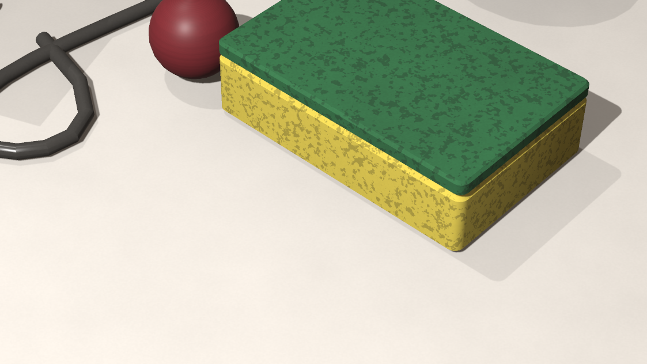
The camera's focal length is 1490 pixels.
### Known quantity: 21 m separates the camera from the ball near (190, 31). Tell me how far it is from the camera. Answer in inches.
It looks closer to 21 in, so I'd double-check that 21 m.

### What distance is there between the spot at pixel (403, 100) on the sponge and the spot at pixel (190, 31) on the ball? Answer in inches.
approximately 3 in

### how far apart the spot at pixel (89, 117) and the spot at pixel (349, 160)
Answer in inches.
approximately 4 in

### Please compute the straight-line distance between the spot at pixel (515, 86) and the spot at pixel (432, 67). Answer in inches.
approximately 1 in

